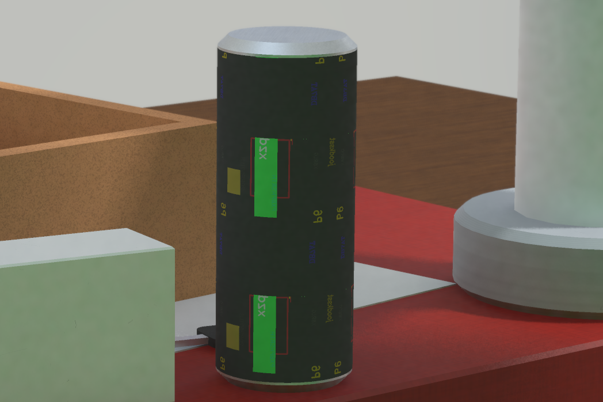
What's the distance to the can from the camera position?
1.09 meters

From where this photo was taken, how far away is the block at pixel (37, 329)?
1.055 meters

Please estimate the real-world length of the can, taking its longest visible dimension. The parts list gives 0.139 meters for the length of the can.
0.139 meters

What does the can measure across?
0.052 meters

